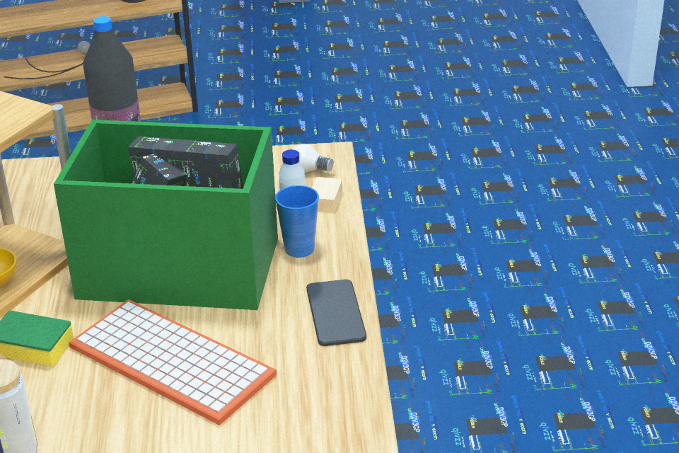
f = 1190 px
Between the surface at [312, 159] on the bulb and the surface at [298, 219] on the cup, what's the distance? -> 0.9 ft or so.
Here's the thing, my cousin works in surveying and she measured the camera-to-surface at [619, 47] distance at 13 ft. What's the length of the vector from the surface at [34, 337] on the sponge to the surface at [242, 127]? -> Straight line: 1.6 ft.
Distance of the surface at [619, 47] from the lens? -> The stated value is 13 ft.
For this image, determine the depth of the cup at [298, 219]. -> 6.6 ft from the camera.
